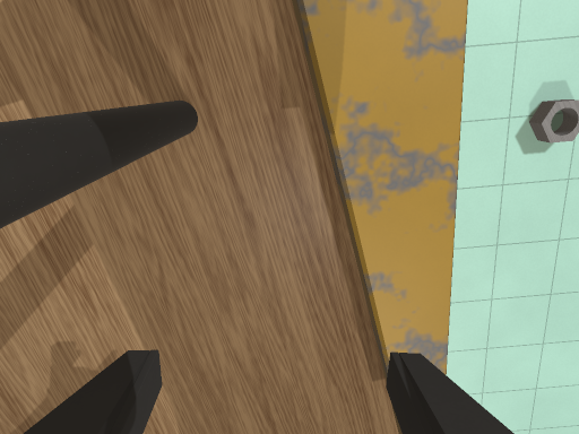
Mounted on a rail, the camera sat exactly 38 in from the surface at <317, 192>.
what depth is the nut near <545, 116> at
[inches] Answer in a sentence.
The camera is 5.3 in from the nut near <545, 116>.

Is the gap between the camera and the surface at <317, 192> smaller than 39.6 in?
Yes

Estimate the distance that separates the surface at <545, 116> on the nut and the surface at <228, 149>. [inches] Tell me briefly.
32.9 in

